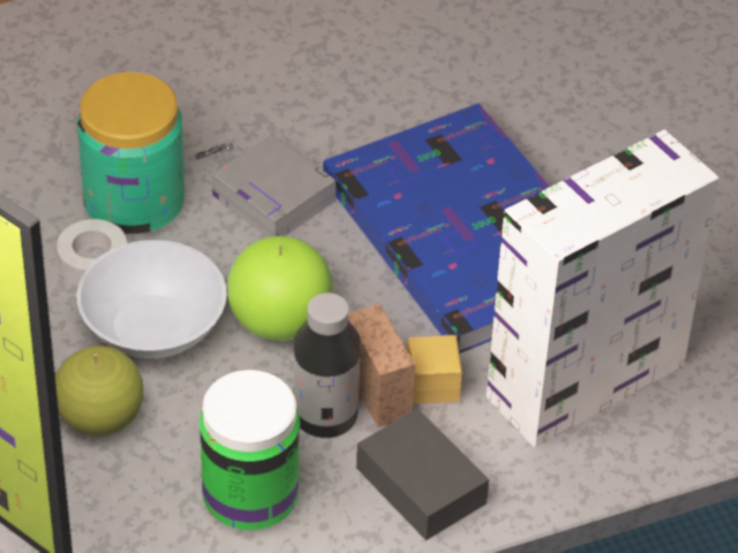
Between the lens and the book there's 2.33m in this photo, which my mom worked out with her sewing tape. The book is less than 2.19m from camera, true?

nope

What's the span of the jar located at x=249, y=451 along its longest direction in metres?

It's 0.14m long.

